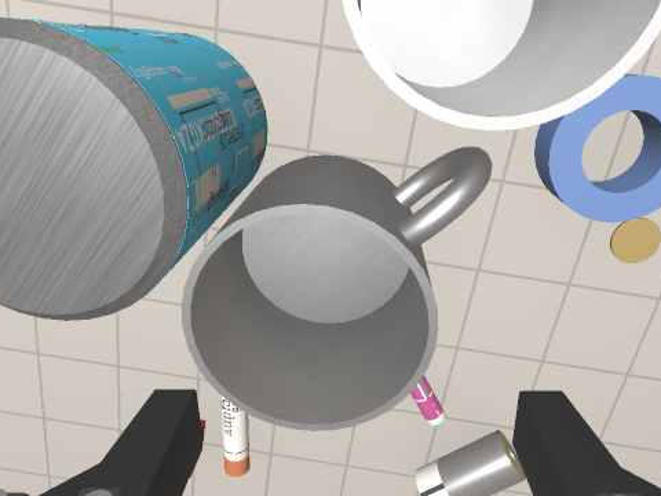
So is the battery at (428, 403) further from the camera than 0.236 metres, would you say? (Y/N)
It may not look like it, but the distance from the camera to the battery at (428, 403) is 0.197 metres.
N
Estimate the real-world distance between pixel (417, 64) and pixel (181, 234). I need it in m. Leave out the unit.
0.098
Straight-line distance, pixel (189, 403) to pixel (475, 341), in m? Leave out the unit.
0.143
